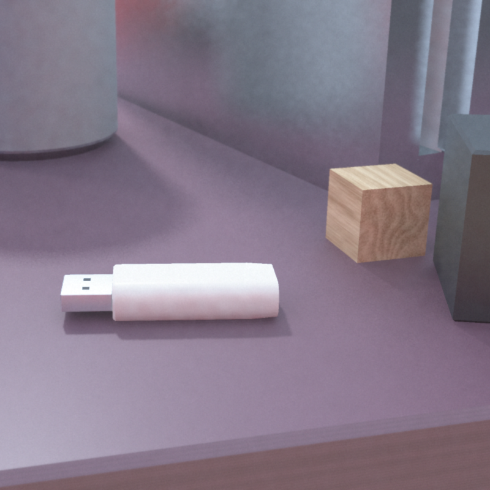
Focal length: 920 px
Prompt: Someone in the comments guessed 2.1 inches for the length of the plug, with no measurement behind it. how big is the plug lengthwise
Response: 2 inches

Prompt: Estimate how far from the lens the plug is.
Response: 8.3 inches

